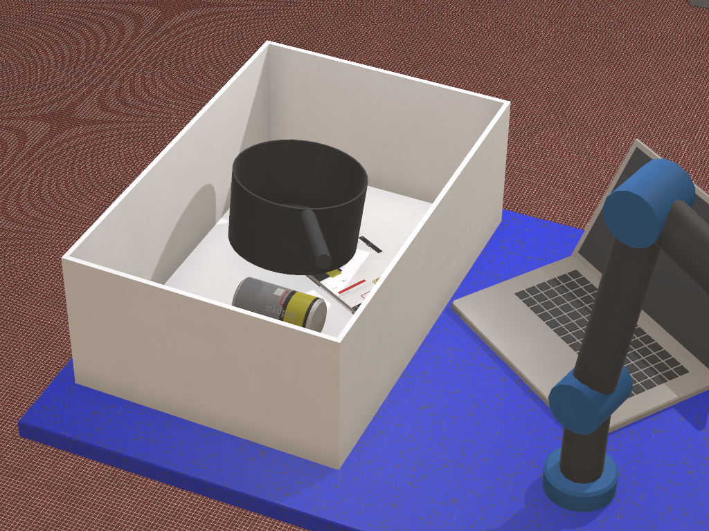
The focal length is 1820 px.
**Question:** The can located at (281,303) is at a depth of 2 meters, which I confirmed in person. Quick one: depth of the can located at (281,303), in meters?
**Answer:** 2

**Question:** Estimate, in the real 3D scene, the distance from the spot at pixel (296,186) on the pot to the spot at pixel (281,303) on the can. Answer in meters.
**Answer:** 0.23

